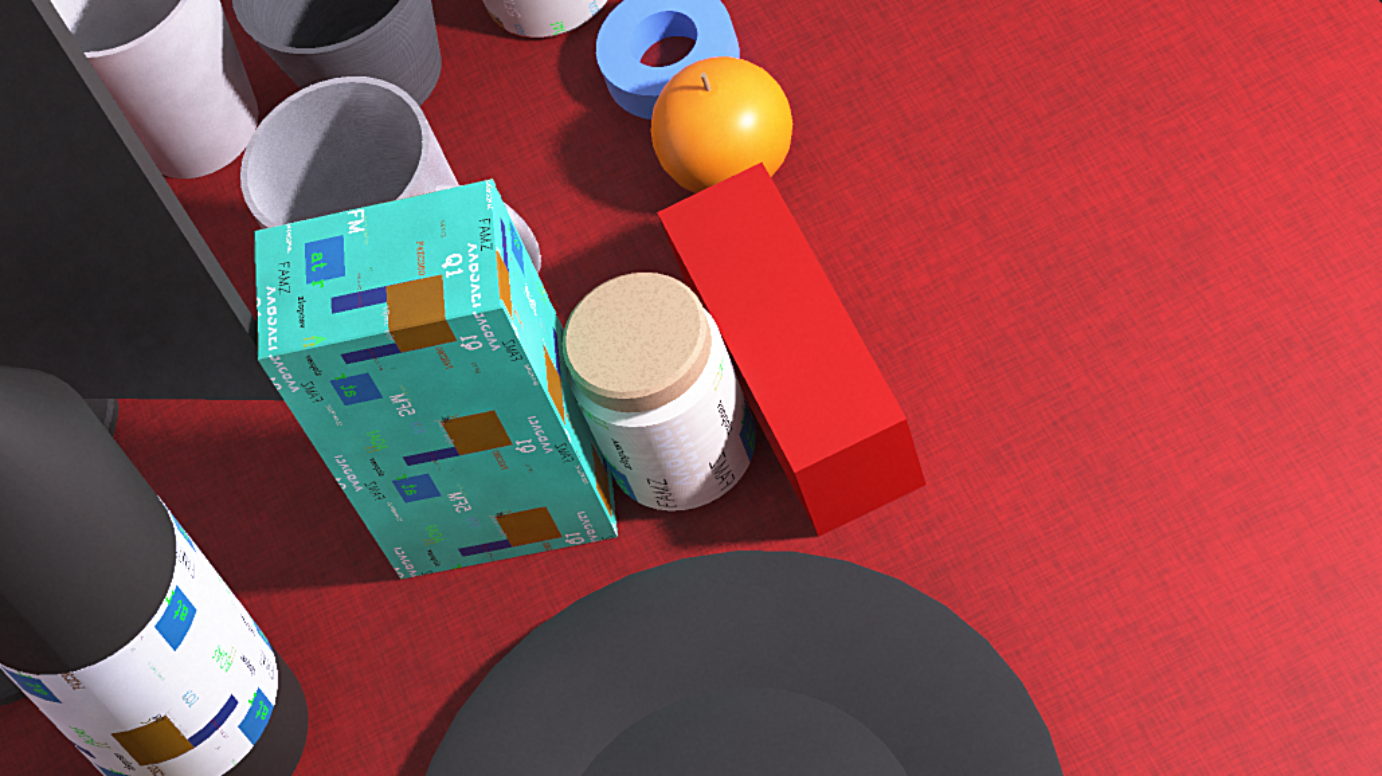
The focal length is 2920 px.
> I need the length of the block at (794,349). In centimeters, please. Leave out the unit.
15.6
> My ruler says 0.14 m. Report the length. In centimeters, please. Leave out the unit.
14
